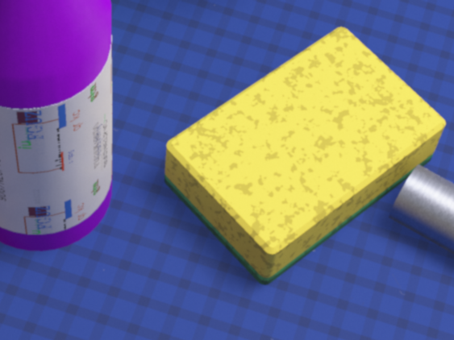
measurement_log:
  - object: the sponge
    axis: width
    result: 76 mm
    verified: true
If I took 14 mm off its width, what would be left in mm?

Going by the figure you gave, it's 62 mm.

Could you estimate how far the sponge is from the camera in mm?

Depth: 547 mm.

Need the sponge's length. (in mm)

112 mm end to end.

